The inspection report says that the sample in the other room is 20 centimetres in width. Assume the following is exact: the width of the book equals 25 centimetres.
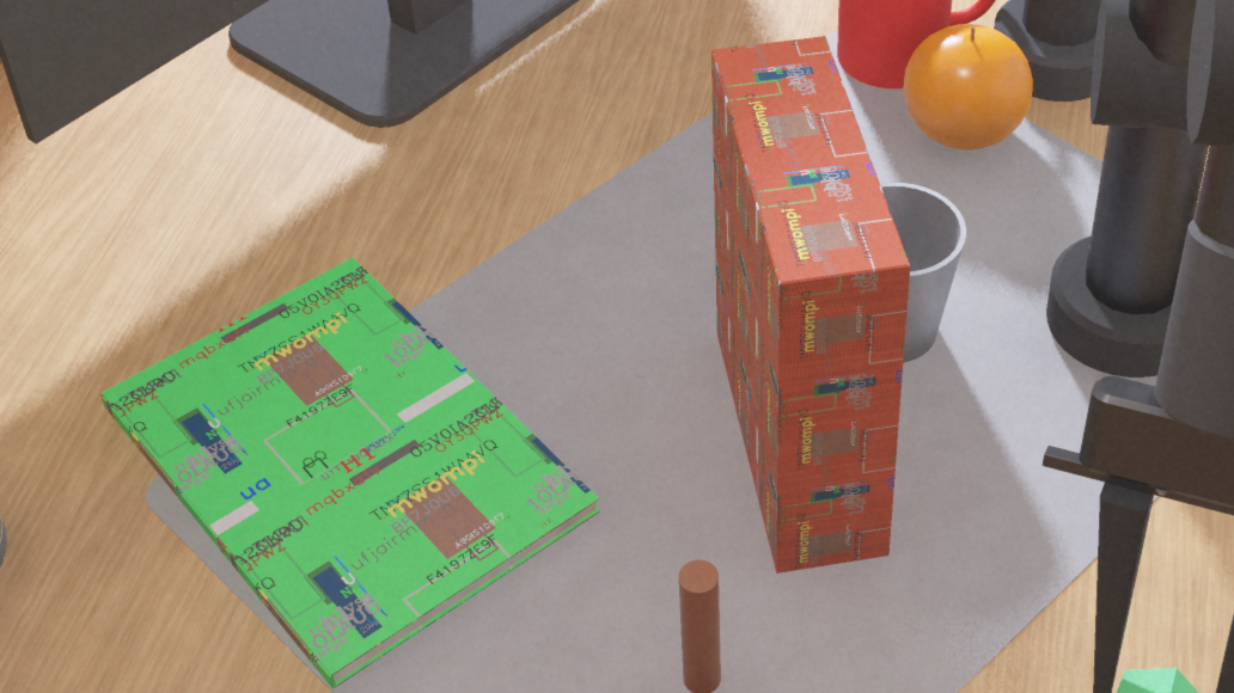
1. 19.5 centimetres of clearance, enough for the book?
no
